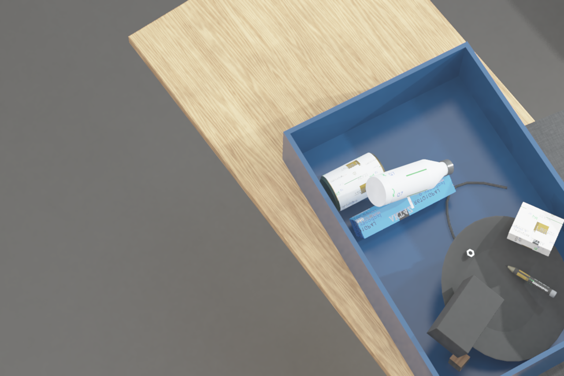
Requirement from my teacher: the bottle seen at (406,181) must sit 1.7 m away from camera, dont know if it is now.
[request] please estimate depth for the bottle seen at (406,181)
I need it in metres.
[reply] Estimated at 2.8 m.
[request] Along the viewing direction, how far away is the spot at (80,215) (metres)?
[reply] That's 3.9 m.
